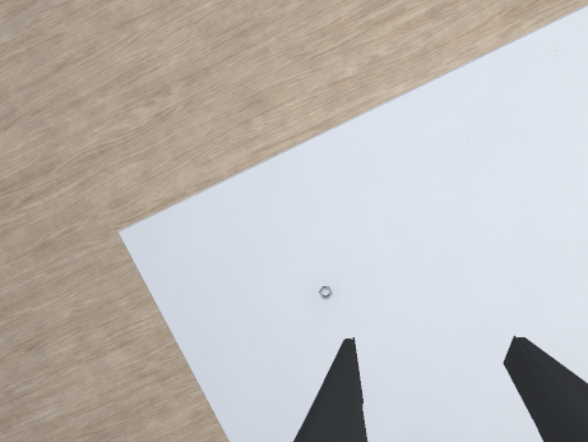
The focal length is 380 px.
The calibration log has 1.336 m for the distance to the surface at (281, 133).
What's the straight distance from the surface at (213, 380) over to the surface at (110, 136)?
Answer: About 1.096 m.
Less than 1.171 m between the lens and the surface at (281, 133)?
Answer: No.
